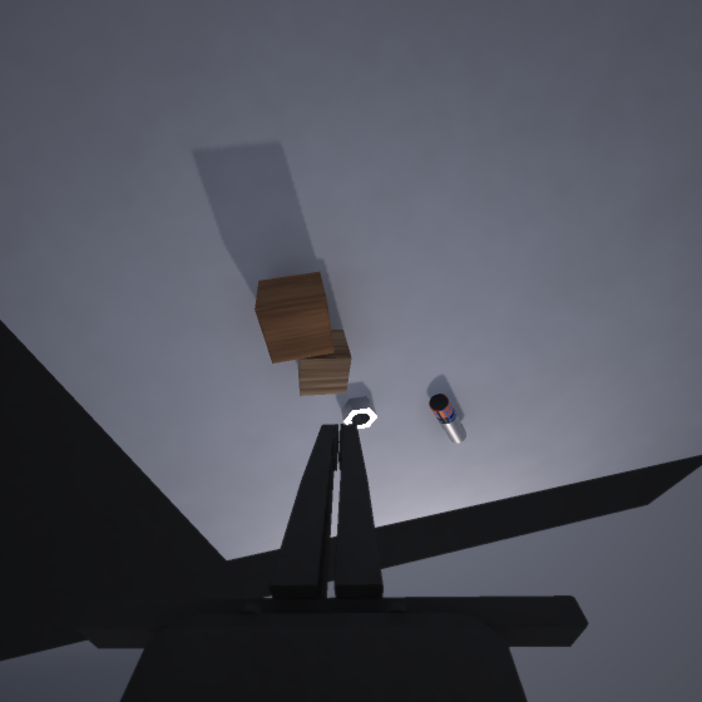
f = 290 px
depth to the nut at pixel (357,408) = 24.1cm
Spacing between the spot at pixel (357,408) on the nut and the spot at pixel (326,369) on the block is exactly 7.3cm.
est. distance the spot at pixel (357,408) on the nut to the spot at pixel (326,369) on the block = 7.3cm
